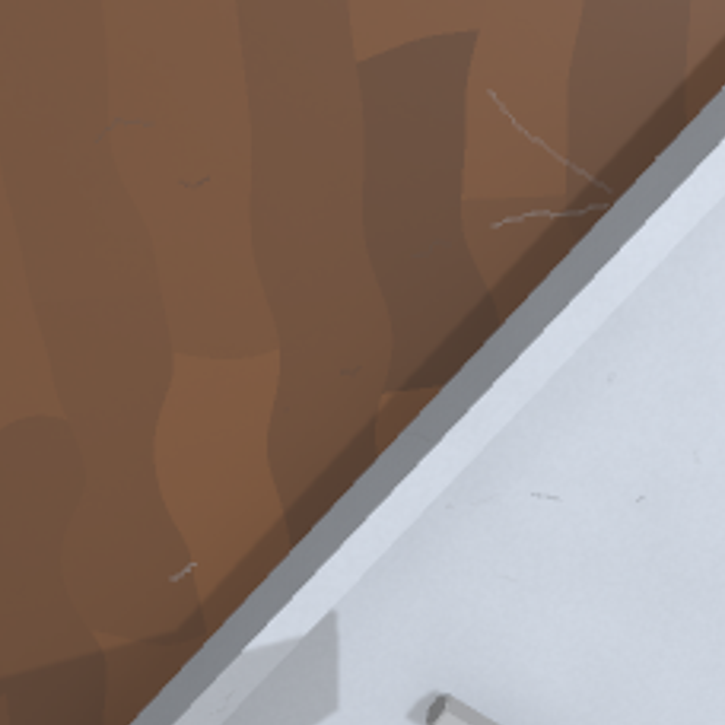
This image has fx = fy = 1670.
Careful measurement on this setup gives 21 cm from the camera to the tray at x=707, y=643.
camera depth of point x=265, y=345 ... 19.5 cm
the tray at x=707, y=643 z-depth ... 21 cm
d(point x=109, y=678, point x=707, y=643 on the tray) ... 7.5 cm
